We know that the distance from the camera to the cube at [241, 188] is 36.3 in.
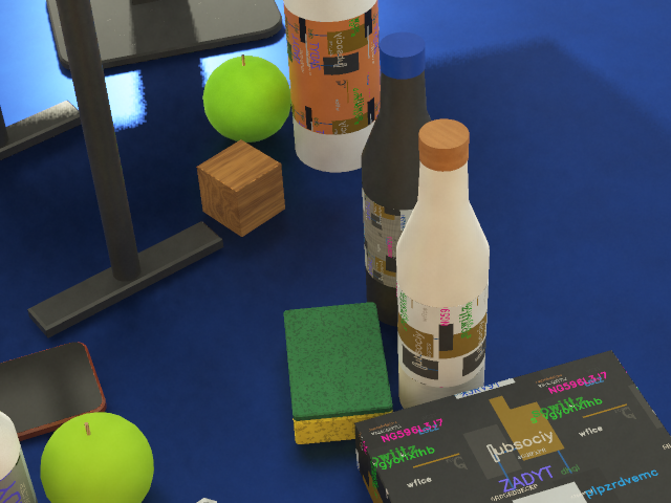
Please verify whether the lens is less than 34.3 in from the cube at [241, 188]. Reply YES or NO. NO
